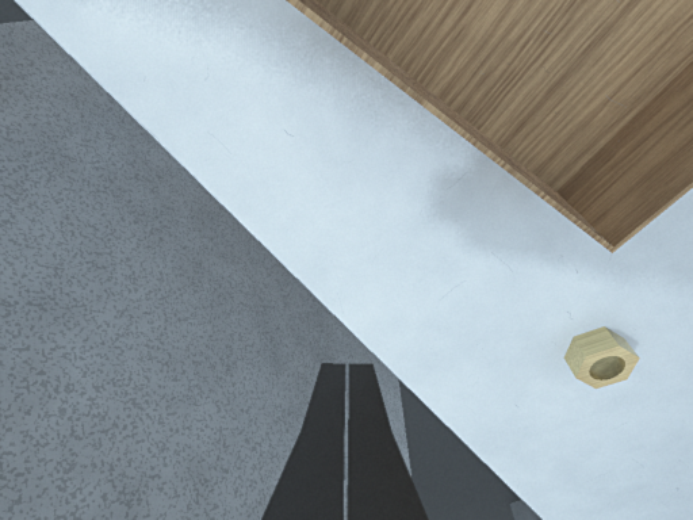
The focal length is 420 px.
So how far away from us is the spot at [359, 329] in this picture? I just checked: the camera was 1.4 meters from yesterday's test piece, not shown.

0.257 meters

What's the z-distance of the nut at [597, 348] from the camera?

0.247 meters

